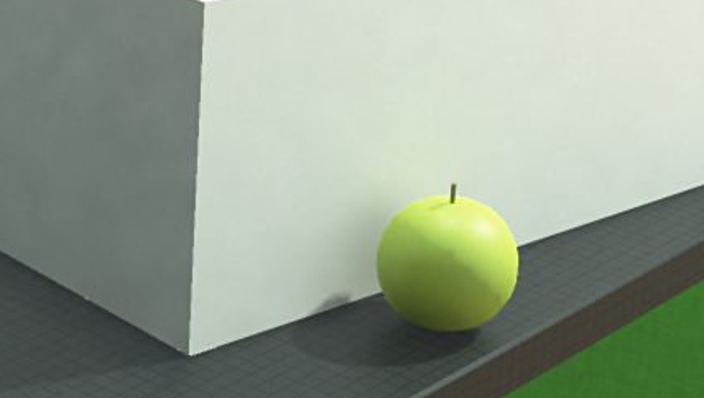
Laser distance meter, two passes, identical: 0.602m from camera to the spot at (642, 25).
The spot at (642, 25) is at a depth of 0.602m.
